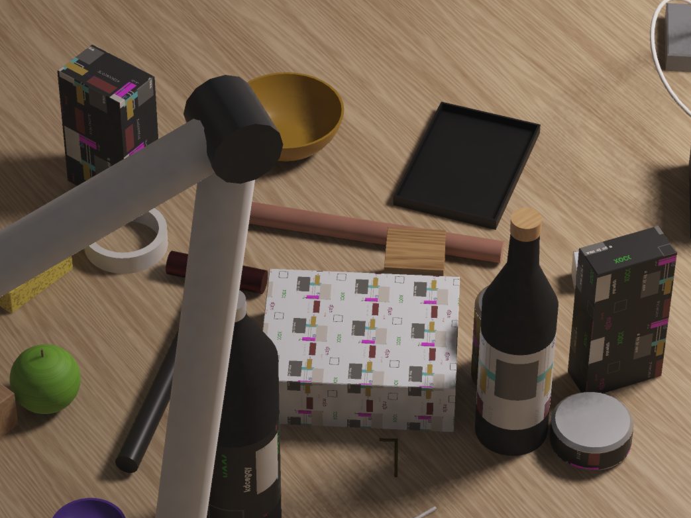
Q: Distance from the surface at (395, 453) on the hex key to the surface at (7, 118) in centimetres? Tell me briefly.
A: Roughly 70 cm.
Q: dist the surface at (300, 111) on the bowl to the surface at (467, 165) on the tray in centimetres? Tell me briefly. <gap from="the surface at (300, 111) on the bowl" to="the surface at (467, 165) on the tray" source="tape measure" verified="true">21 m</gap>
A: That 21 m doesn't fit this picture. I'd estimate 21 cm.
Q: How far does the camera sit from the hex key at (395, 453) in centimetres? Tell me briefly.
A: Depth: 268 cm.
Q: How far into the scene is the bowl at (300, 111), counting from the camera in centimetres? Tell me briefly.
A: I'd say 306 cm.
